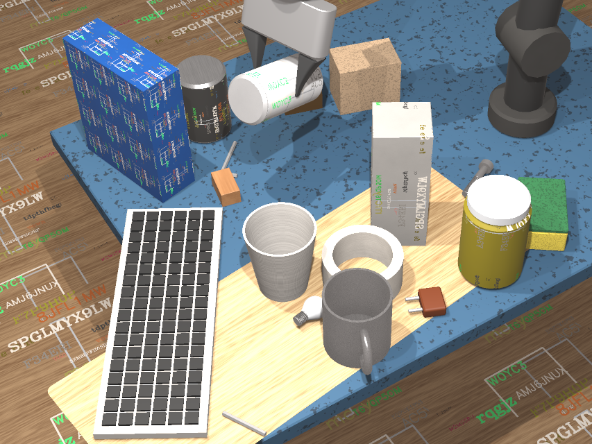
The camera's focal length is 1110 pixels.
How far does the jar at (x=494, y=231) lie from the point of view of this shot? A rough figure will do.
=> approximately 132 cm
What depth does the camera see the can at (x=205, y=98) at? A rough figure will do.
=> approximately 155 cm
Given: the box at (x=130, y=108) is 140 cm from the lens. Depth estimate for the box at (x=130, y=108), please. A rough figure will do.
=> 140 cm
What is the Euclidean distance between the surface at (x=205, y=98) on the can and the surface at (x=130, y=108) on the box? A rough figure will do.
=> approximately 14 cm
